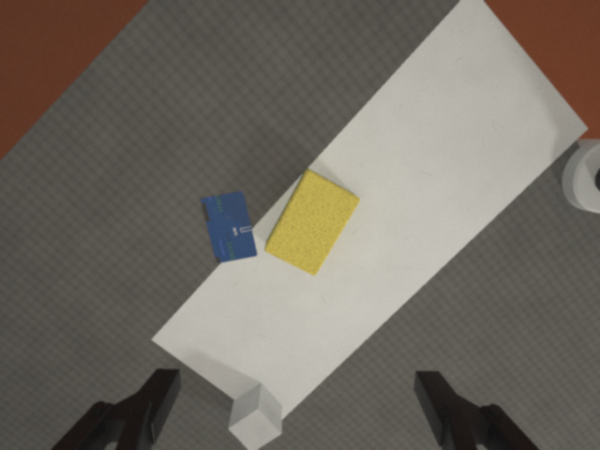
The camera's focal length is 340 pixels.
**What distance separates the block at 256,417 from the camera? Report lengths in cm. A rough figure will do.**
~44 cm

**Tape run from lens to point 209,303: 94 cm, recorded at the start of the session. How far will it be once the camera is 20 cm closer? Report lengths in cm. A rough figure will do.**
74 cm

